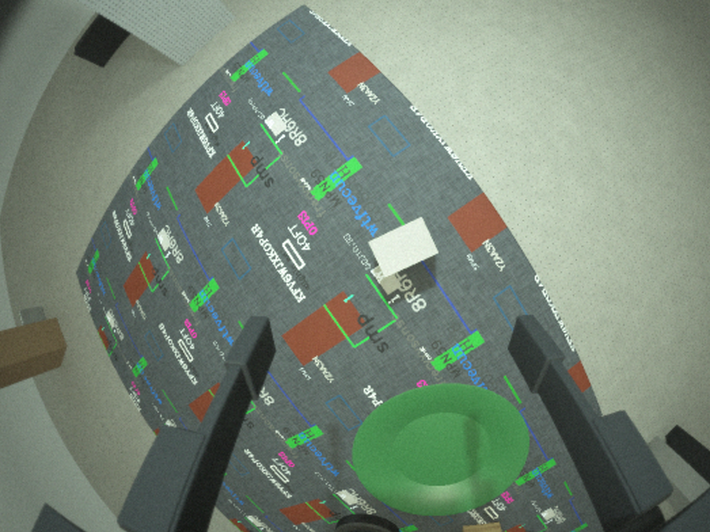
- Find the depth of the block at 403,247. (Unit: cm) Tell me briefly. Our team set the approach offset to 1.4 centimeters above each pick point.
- The depth is 21.9 centimeters.
